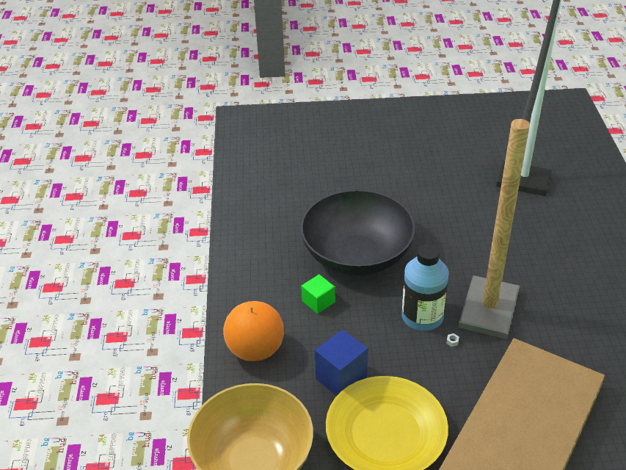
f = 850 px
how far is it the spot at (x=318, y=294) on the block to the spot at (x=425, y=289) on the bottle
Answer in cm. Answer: Around 16.2 cm.
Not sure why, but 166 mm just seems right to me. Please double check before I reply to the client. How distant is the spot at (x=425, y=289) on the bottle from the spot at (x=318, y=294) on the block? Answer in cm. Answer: Around 16.2 cm.
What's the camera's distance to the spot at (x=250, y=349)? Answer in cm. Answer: Around 114.6 cm.
